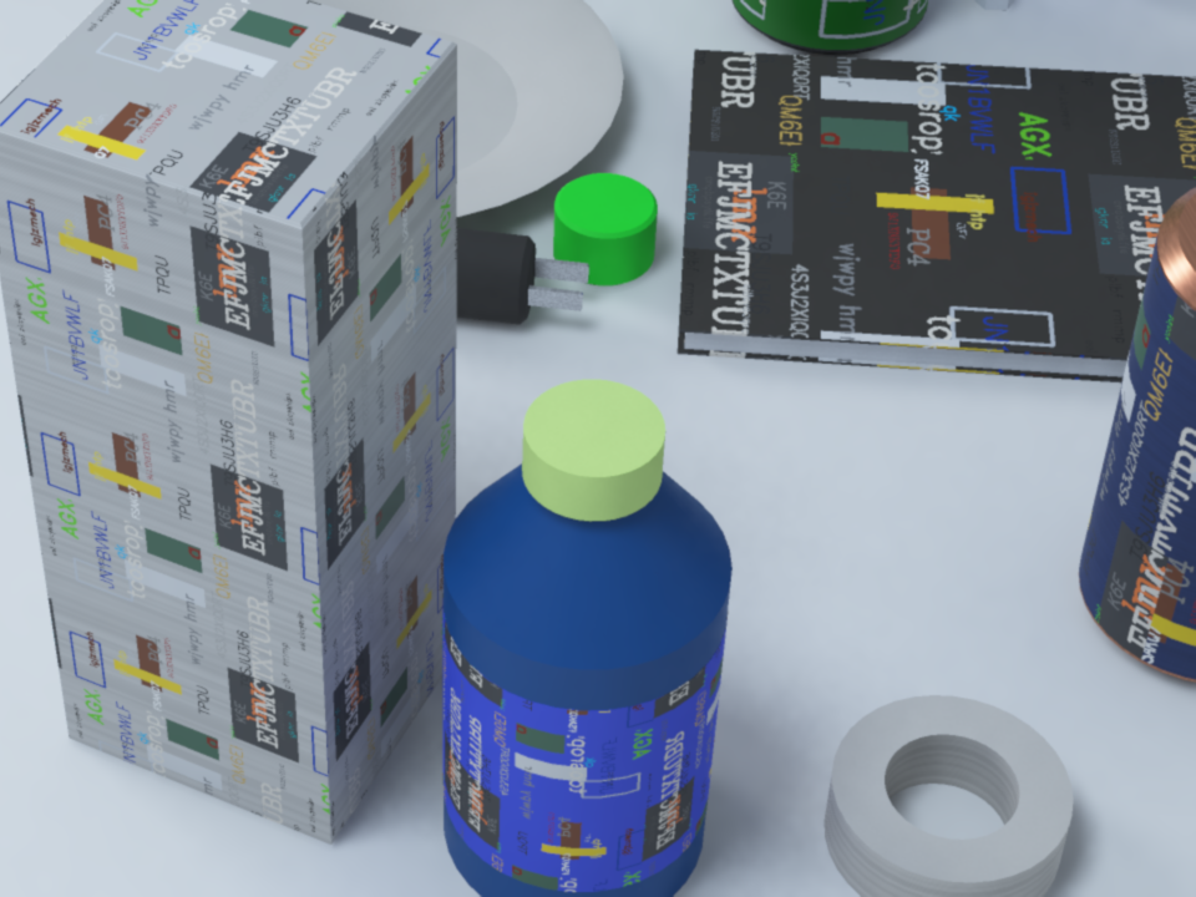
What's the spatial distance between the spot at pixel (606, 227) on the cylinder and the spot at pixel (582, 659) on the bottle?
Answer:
Between the spot at pixel (606, 227) on the cylinder and the spot at pixel (582, 659) on the bottle, the distance is 9.7 in.
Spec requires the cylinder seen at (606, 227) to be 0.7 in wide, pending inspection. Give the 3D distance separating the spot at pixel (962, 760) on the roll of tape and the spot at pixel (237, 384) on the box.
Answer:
The vector from the spot at pixel (962, 760) on the roll of tape to the spot at pixel (237, 384) on the box has a length of 8.6 in.
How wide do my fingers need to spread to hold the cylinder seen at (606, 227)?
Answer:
The cylinder seen at (606, 227) measures 1.2 in across.
